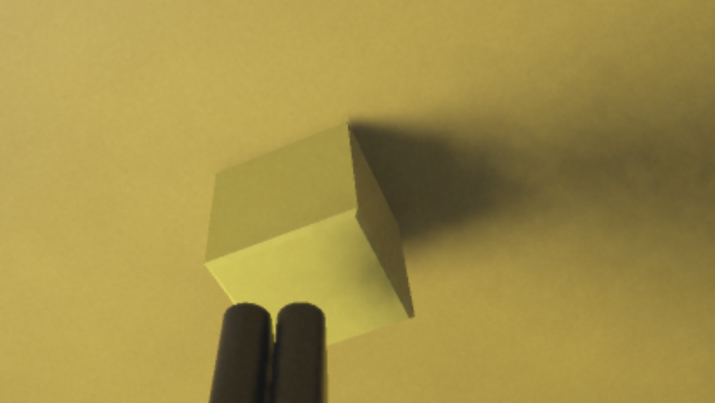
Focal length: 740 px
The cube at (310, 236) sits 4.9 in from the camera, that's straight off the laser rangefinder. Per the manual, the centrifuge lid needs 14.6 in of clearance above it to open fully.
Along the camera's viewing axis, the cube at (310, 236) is 4.9 in out.
